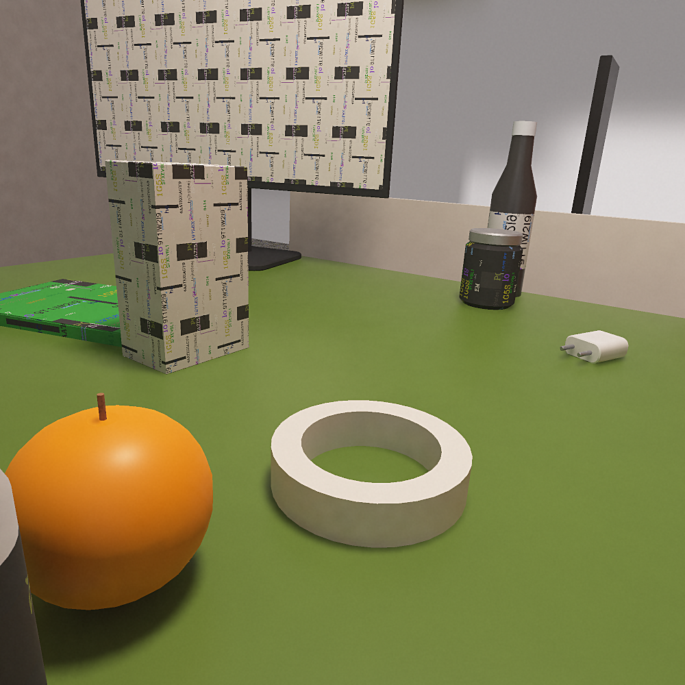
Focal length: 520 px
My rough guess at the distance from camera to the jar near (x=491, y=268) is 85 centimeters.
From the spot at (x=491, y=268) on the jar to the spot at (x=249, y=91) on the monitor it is 48 centimeters.
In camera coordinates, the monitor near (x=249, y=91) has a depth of 82 centimeters.
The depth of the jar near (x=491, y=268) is 65 centimeters.
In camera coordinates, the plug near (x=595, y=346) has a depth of 49 centimeters.
